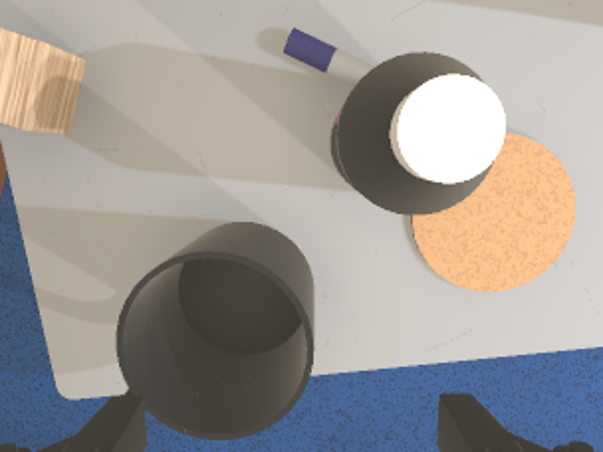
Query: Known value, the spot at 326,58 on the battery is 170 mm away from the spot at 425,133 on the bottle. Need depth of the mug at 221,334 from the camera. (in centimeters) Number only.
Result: 35.7
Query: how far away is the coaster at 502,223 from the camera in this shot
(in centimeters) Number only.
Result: 33.9
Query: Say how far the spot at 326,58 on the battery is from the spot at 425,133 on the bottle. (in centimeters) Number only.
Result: 17
